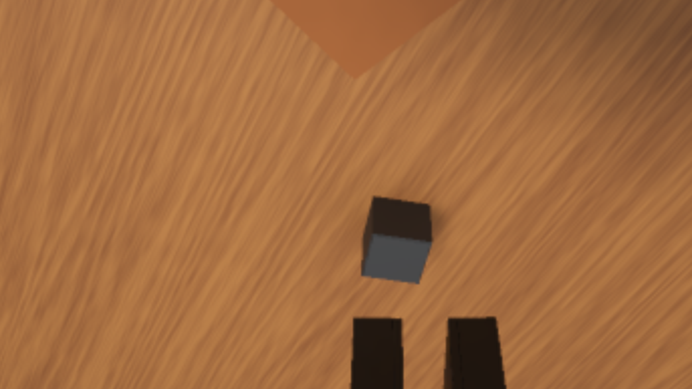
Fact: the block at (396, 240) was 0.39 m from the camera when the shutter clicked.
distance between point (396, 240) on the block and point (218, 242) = 0.103 m
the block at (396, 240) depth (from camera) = 0.39 m
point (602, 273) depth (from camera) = 0.441 m
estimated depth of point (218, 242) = 0.437 m
